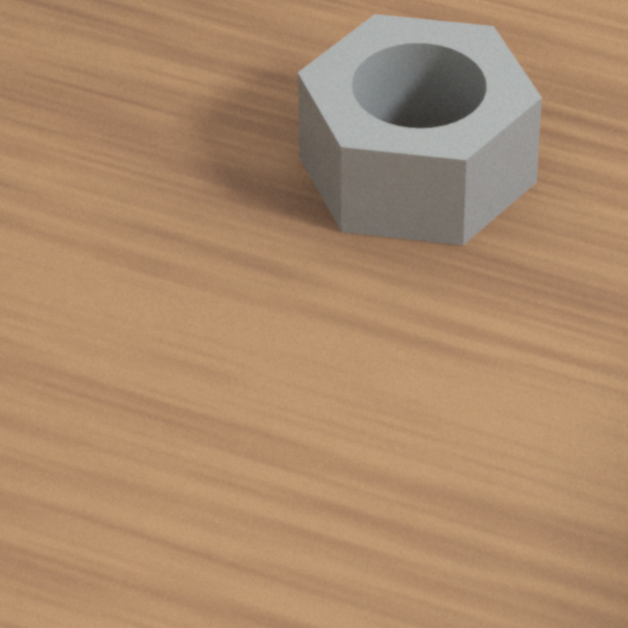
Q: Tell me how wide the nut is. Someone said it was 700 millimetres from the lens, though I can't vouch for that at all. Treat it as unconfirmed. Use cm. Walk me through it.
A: Distance ≈ 49.6 cm
Edge pixels: (298, 117), (538, 141)
Apparent size = √((538 - 298)² + (141 - 117)²) = 241 px
Focal length ≈ 2740 px
Real size = distance × apparent size / focal length = 49.6 × 241 / 2740 = 4.4 cm
